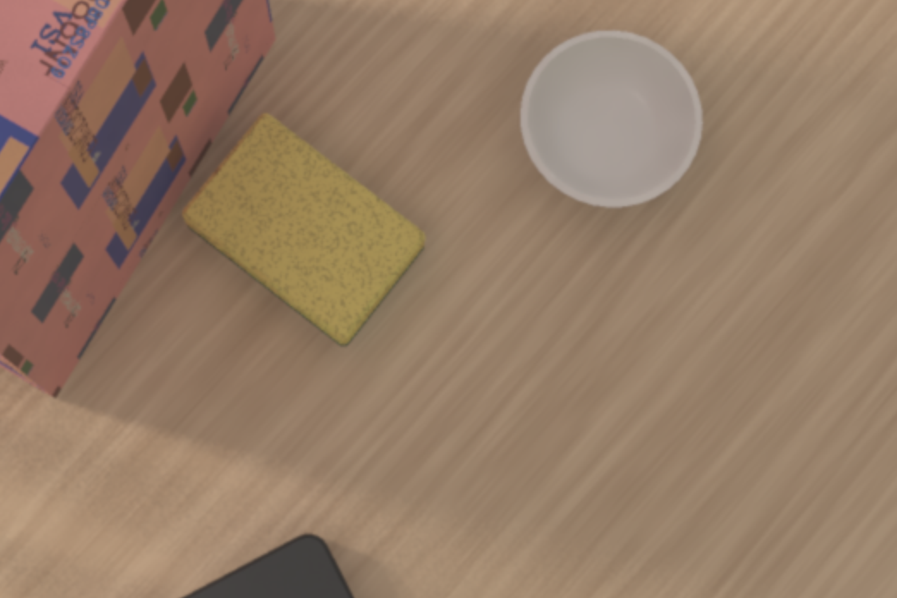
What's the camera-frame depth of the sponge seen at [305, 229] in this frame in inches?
Approximately 37.9 inches
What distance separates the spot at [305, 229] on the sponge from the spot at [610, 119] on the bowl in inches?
Approximately 5.9 inches
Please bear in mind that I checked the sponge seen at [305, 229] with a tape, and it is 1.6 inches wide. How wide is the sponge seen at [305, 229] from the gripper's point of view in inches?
1.6 inches
